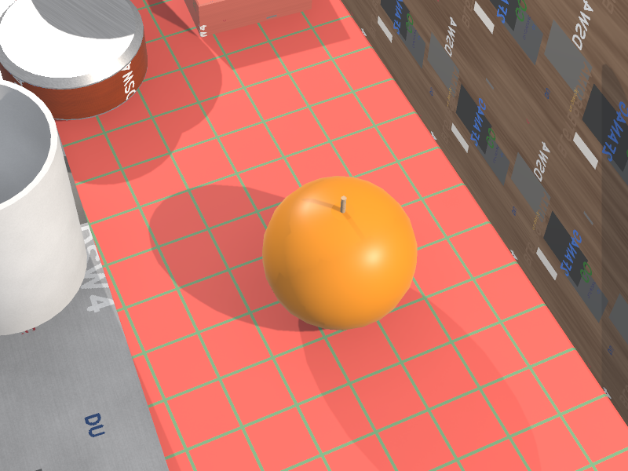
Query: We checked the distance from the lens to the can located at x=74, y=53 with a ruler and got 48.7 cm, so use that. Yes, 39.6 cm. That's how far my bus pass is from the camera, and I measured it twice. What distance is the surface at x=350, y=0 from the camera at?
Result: 97.2 cm
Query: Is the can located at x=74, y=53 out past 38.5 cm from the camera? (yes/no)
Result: yes
